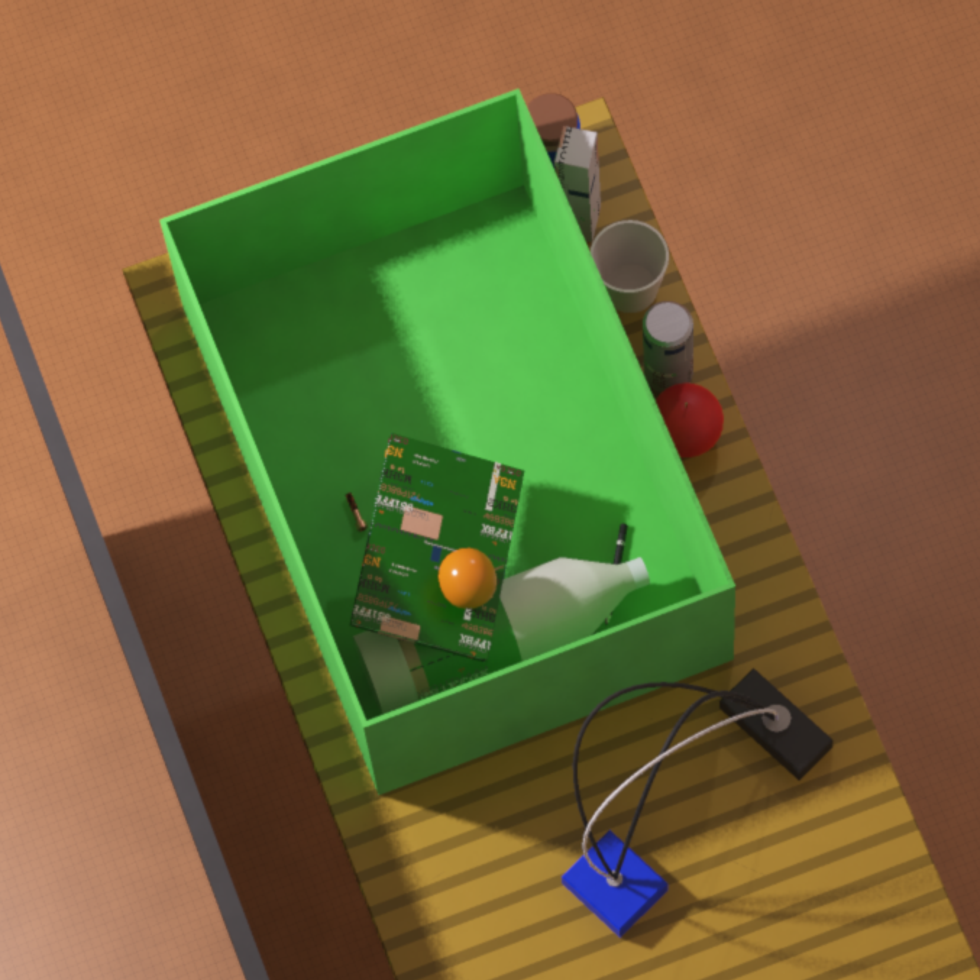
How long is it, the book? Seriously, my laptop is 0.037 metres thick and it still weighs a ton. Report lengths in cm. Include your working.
Distance ~ 452.7 cm
Edges: (418, 644), (458, 452)
Size in pixels = sqrt((458 - 418)**2 + (644 - 452)**2) = 196 px
Focal length ~ 4380 px
True size = distance * size in pixels / focal length = 452.7 * 196 / 4380 = 20.3 cm
